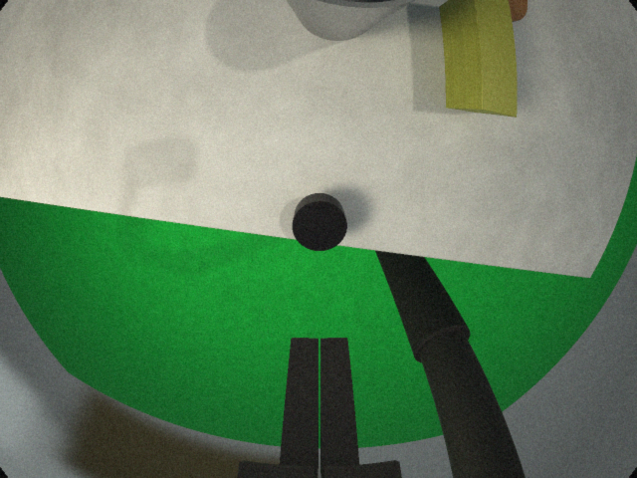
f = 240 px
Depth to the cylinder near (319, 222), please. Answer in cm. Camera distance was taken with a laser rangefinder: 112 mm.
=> 11.2 cm
